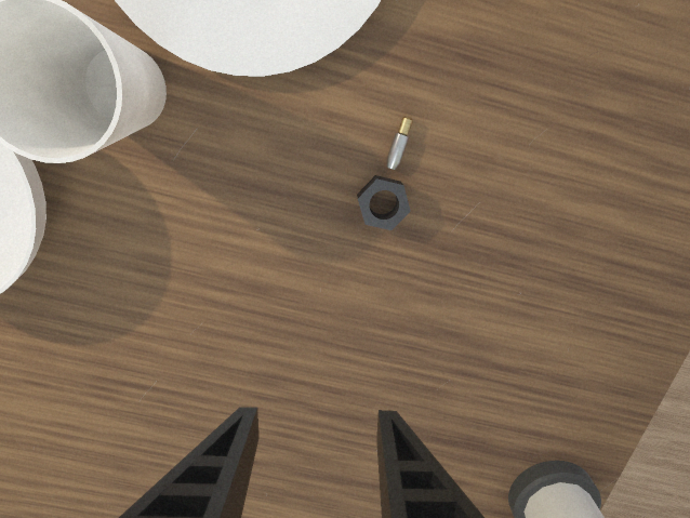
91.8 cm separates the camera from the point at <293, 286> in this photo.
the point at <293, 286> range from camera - 91.8 cm
